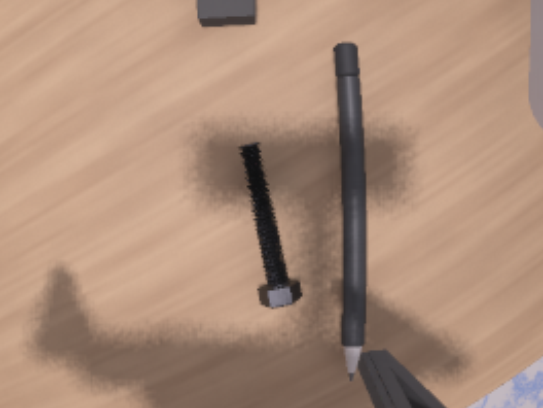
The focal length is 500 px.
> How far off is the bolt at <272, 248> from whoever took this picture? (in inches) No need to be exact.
7 in.
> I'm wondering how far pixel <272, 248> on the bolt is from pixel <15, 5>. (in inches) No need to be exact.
5 in.
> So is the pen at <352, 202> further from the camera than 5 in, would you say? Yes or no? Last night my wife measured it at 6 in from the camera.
Yes.
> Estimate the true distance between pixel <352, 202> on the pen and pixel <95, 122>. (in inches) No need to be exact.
3 in.
